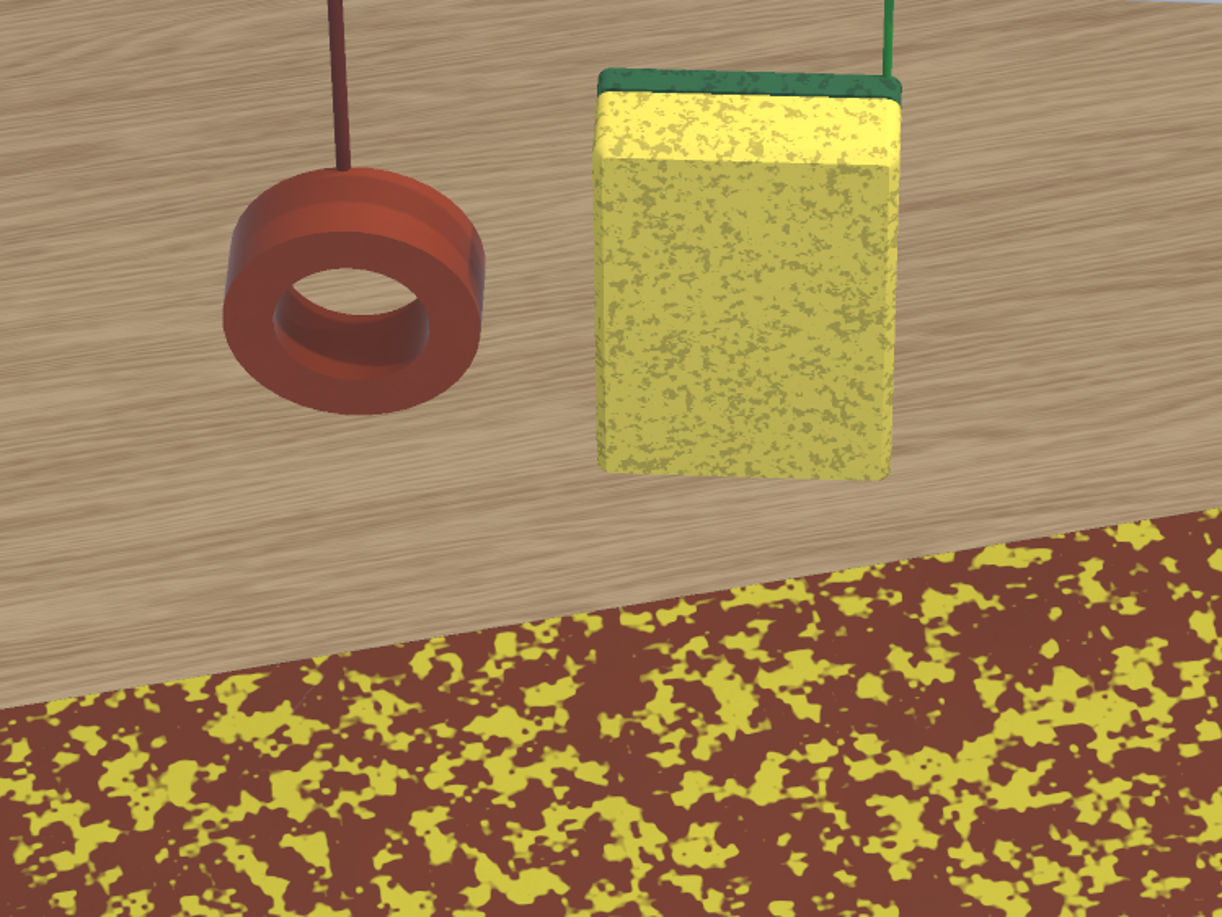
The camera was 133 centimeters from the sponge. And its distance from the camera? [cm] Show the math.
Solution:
Depth: about 133.0 cm (given)
Answer: 133.0 cm
